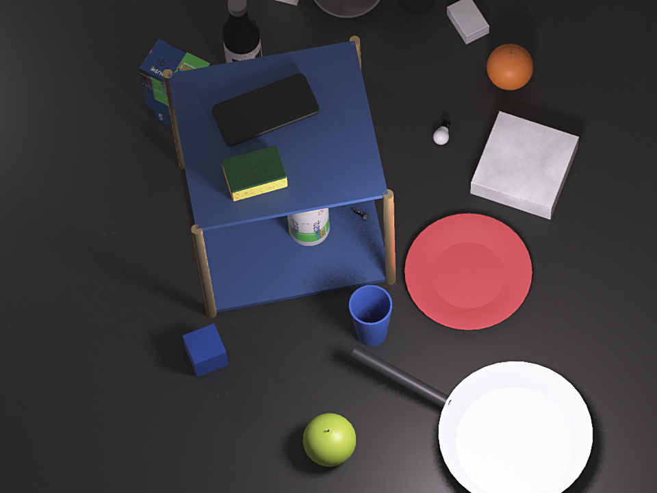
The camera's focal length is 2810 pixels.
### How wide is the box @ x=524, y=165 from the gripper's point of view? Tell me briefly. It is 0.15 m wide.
0.15 m wide.

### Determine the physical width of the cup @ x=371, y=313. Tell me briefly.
0.07 m

